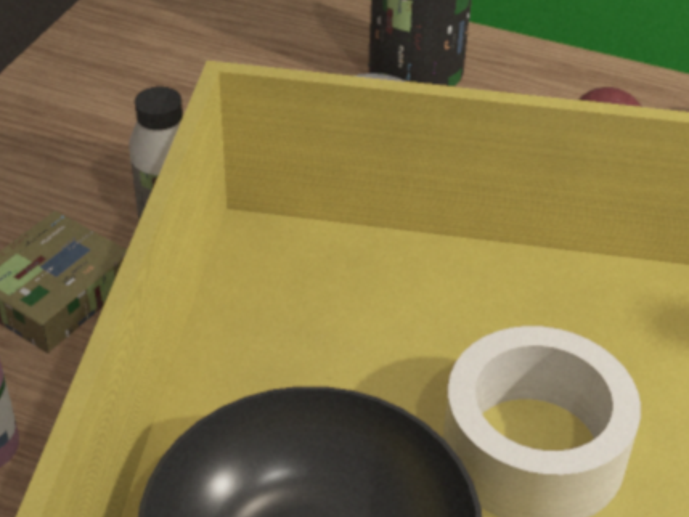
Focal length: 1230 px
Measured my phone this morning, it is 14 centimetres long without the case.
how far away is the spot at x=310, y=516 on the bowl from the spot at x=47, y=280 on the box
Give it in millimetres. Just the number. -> 233
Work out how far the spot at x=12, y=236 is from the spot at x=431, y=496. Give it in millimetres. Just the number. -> 357
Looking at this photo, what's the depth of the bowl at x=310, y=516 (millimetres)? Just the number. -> 677
